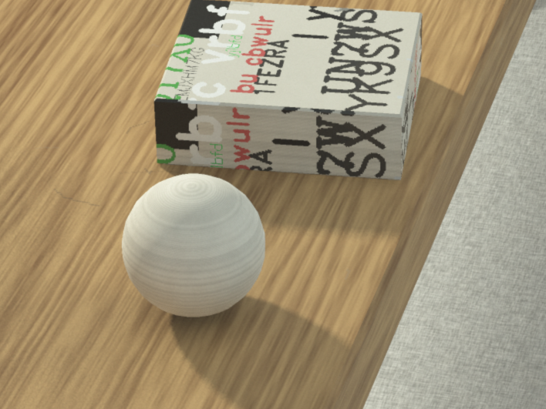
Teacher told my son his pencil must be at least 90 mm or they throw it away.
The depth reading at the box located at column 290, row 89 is 776 mm.
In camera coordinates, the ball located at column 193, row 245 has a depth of 689 mm.
